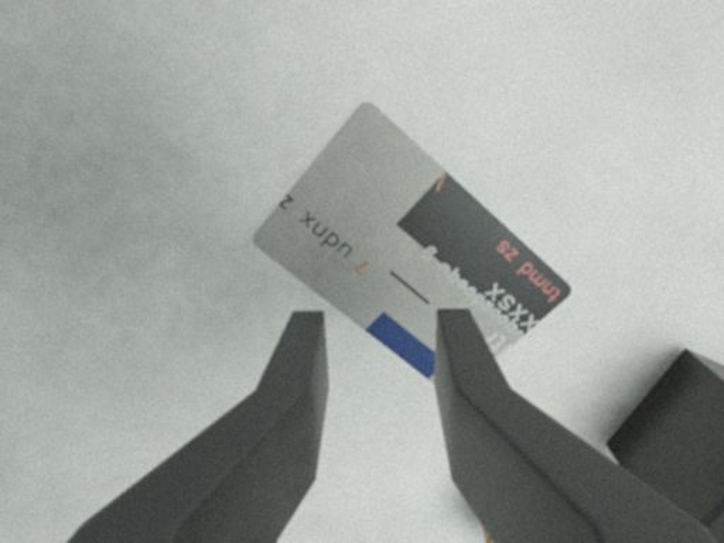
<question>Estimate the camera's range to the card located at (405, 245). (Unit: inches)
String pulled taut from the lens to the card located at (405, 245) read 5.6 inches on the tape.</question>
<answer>Depth: 5.6 inches.</answer>
